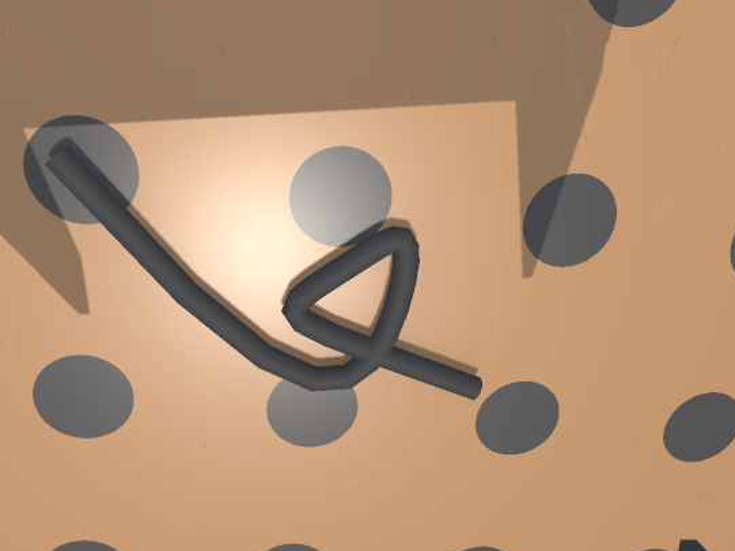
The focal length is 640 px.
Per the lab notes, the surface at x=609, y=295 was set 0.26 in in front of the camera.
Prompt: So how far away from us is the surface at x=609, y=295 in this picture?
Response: Roughly 7 in. The 0.26 in figure must have the wrong number or unit.

